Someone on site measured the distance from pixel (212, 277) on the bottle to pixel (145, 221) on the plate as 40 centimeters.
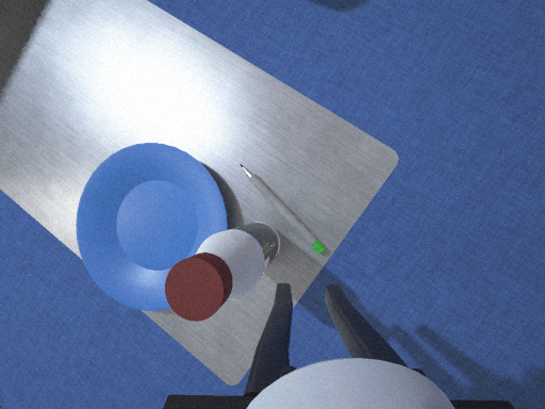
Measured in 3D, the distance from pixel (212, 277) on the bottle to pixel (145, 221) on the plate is 40 centimeters.
